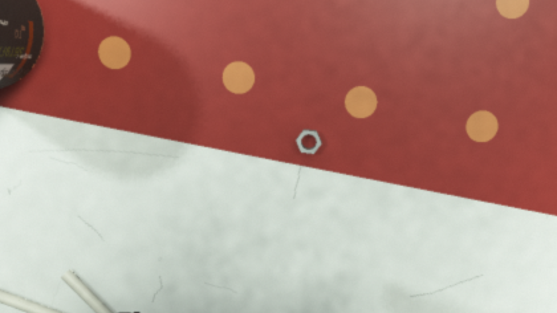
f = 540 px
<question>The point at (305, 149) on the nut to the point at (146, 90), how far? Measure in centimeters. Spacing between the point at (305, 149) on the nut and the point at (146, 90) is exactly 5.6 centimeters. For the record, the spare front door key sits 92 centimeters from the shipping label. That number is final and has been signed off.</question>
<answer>Based on your figure, 5.6 centimeters.</answer>
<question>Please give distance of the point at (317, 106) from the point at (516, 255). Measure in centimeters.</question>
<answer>It comes to 8.6 centimeters.</answer>
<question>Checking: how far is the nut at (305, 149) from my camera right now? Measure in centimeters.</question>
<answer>That's 17.6 centimeters.</answer>
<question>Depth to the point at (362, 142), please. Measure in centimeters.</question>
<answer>Depth: 17.8 centimeters.</answer>
